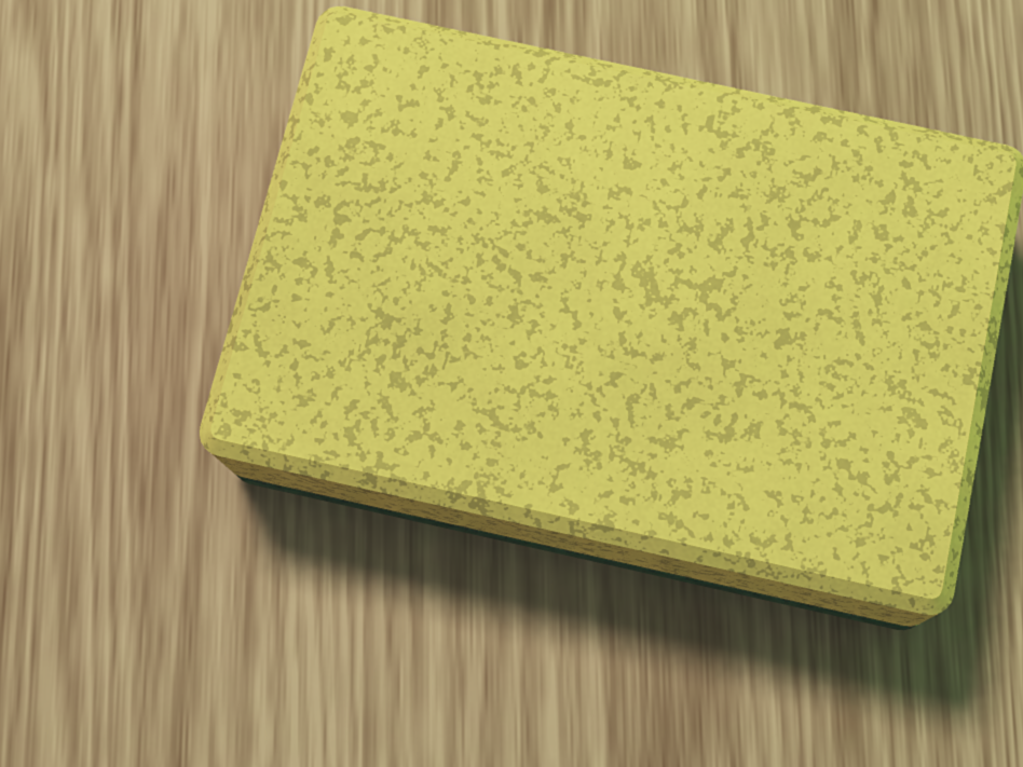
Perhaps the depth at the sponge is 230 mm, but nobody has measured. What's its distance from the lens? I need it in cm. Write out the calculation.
Physical span ≈ 10.7 cm
Opposite edges: (254, 240), (987, 395)
Span in the image = sqrt((987 - 254)^2 + (395 - 240)^2) = 749 px
Focal length ≈ 1840 px
Distance from the camera = focal length * physical span / span in the image = 1840 * 10.7 / 749 = 26.3 cm
